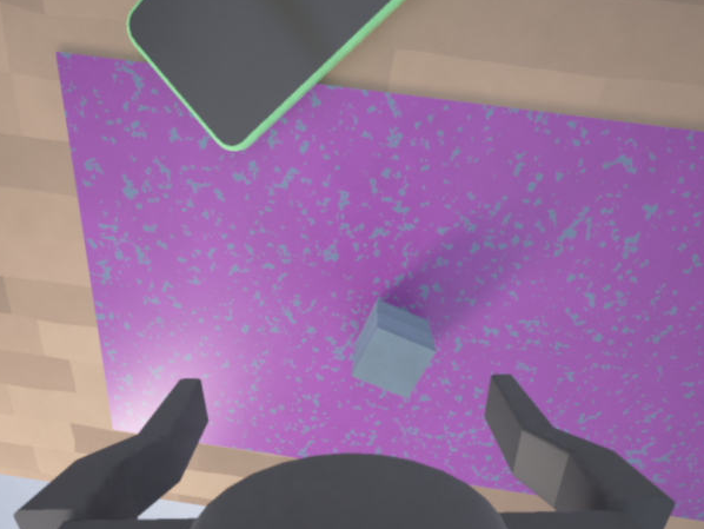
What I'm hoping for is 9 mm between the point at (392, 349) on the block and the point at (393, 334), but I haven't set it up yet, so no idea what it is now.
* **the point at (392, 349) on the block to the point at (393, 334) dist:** 8 mm
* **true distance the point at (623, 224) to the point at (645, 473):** 163 mm
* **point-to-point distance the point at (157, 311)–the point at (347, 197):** 128 mm
